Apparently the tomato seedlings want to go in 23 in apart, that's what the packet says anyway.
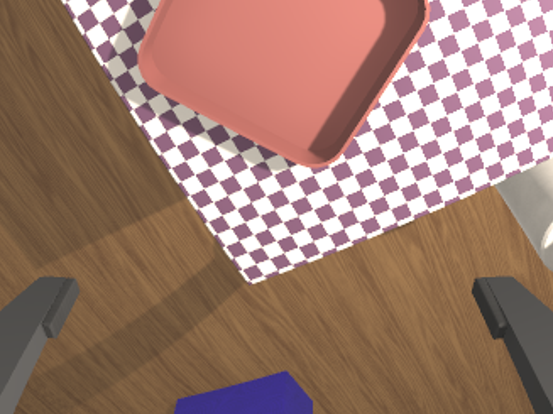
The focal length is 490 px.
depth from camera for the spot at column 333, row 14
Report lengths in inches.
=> 13.9 in
